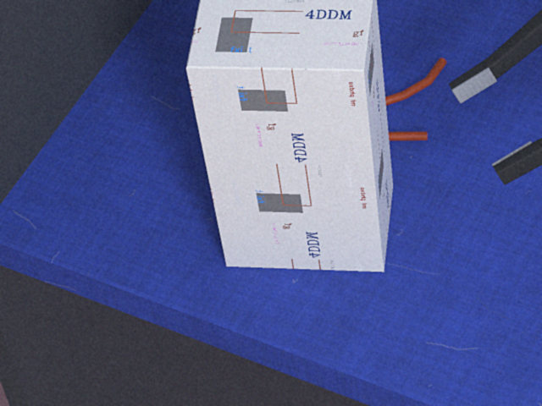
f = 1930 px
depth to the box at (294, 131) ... 108.3 cm
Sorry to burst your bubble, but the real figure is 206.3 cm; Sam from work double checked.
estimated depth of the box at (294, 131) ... 206.3 cm
